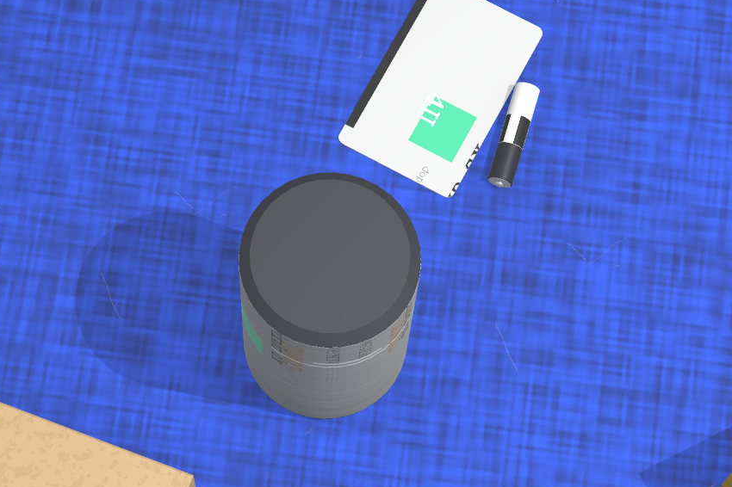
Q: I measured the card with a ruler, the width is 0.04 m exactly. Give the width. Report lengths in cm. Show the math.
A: True size ≈ 4.0 cm, as given
There's nothing to calculate: the width is 4.0 cm.
